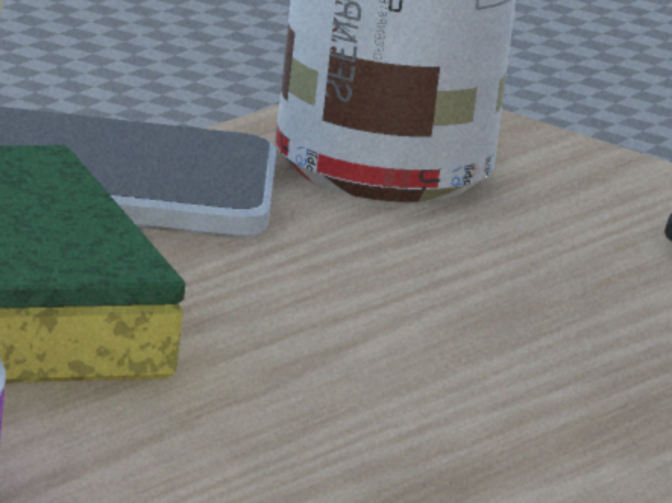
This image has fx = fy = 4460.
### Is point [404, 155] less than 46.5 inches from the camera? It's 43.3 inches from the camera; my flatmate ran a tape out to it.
Yes

